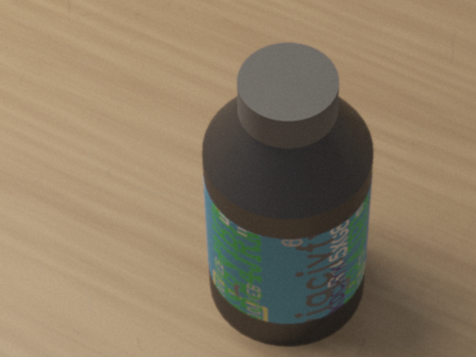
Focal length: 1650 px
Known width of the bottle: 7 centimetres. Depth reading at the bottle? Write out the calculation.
Actual size = 7.0 cm (as stated)
Endpoints: (204, 194), (370, 194)
Size in pixels = 370 − 204 = 166 px
Depth = focal length × actual size ÷ size in pixels = 1650 × 7.0 ÷ 166 = 69.6 cm
